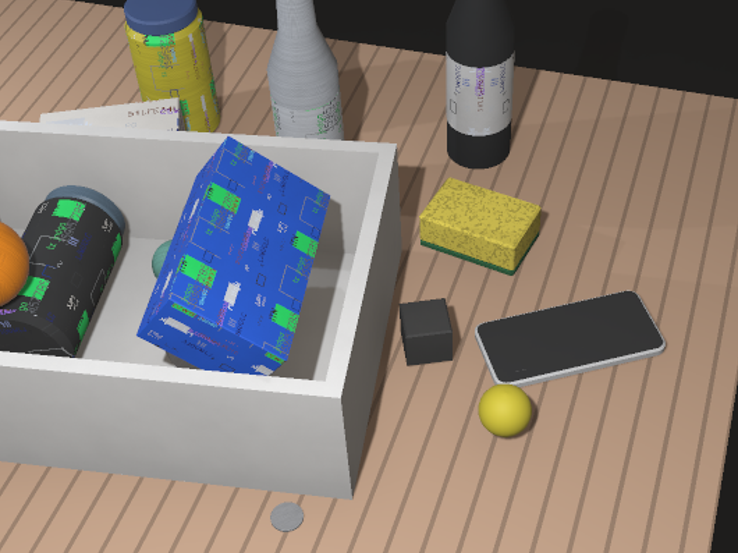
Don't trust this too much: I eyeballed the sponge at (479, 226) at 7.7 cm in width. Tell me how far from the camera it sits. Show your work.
True size ≈ 6.4 cm
Edges: (467, 259), (490, 191)
Size in the image = √((490 − 467)² + (259 − 191)²) = 72 px
Focal length ≈ 1170 px
Depth = focal length × true size ÷ size in the image = 1170 × 6.4 ÷ 72 = 104.0 cm
